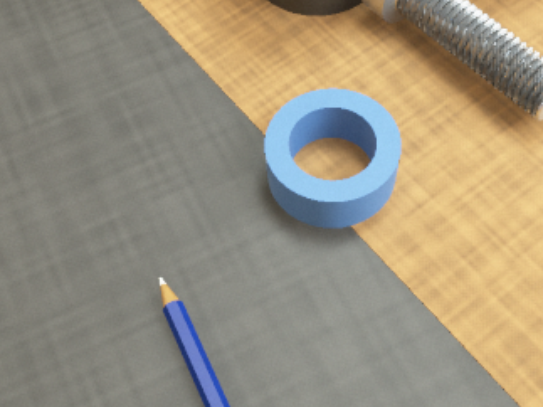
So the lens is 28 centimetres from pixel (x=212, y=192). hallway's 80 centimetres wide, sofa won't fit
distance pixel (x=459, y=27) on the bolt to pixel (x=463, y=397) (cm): 14
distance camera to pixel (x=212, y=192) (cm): 28
